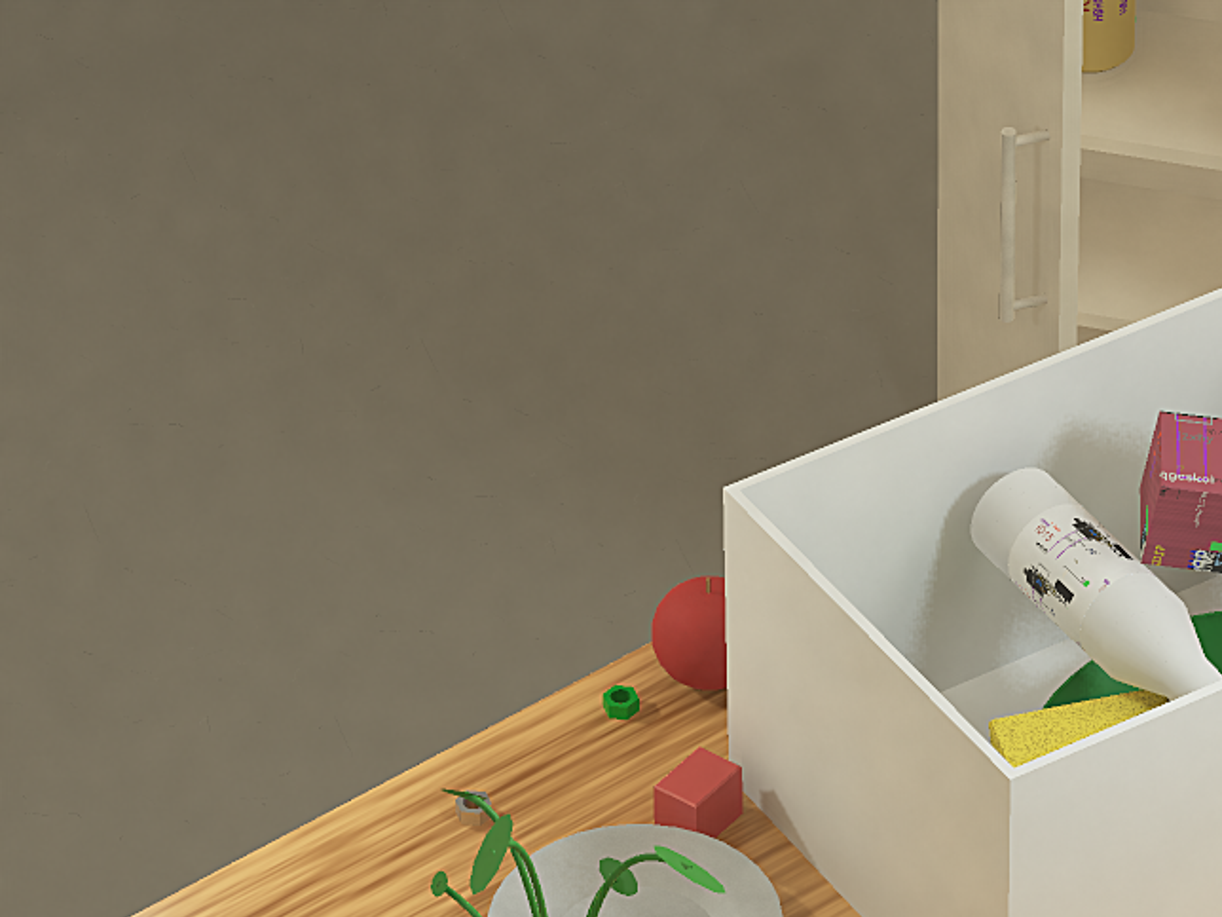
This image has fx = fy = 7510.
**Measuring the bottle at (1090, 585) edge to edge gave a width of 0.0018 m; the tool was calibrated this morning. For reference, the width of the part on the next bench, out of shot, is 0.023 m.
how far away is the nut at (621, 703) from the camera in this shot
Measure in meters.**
4.48 m

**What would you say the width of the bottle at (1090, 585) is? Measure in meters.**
About 0.06 m, going by the photo. Is 0.0018 m a typo?

